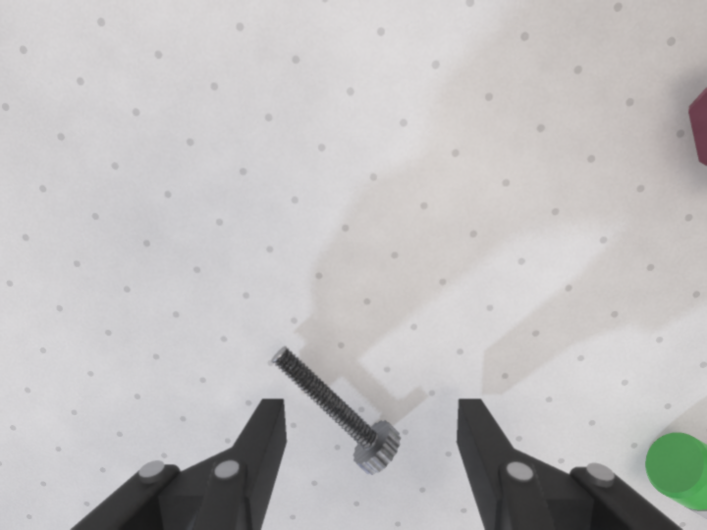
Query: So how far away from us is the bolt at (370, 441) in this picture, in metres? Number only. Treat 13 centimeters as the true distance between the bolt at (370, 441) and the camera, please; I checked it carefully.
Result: 0.13
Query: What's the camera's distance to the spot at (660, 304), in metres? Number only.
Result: 0.127
